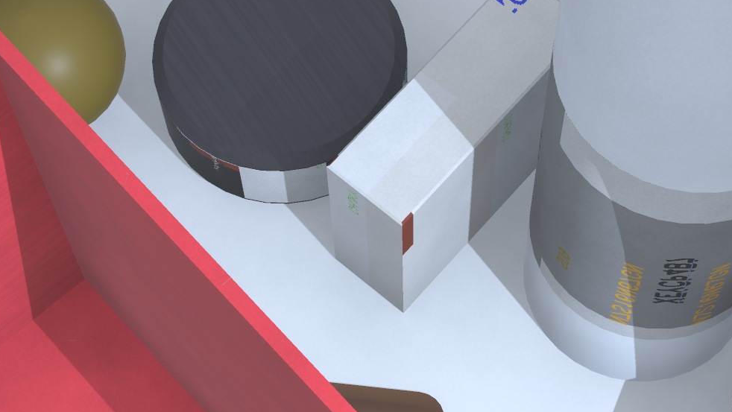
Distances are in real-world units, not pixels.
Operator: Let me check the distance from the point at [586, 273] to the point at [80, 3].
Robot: Around 19.2 centimeters.
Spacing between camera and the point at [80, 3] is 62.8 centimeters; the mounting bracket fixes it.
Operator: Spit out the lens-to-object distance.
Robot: 62.8 centimeters.
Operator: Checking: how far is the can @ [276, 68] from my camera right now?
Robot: Around 63.4 centimeters.
